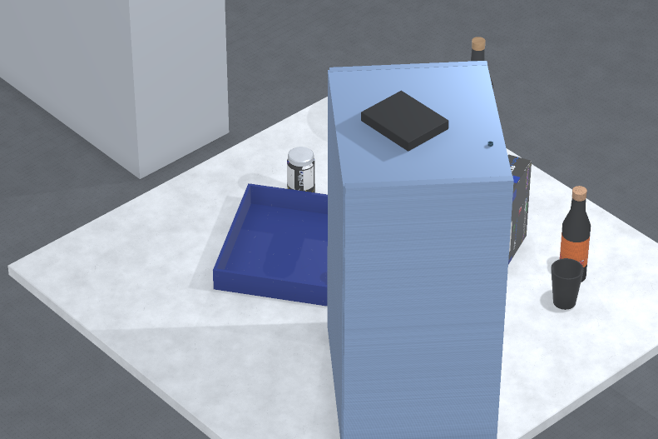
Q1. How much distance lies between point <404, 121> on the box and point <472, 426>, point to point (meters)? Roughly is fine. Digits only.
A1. 0.7

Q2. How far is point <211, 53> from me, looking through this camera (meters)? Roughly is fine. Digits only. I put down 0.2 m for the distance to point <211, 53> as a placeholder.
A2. 6.4

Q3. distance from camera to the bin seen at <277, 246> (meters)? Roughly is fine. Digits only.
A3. 5.1

